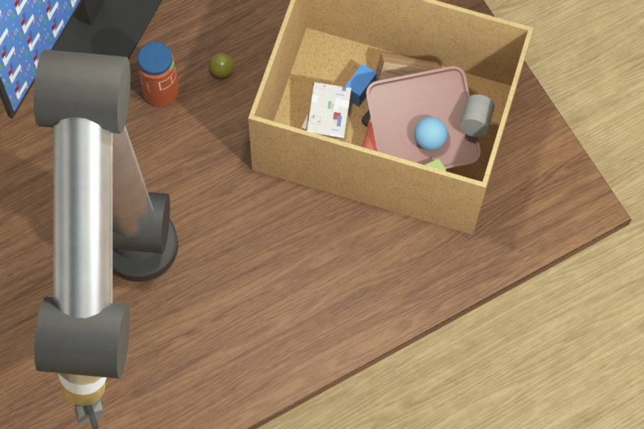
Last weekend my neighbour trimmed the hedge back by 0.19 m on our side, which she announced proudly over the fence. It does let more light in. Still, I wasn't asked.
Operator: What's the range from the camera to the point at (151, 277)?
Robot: 2.79 m
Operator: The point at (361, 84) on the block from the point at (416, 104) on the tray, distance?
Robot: 0.12 m
